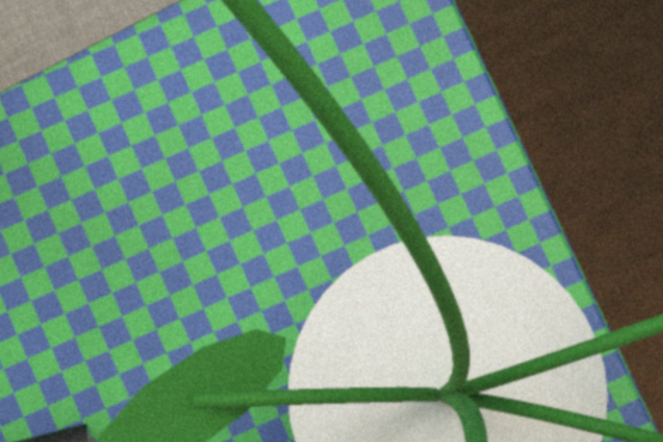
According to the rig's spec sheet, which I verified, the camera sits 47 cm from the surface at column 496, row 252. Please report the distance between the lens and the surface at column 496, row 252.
47 cm
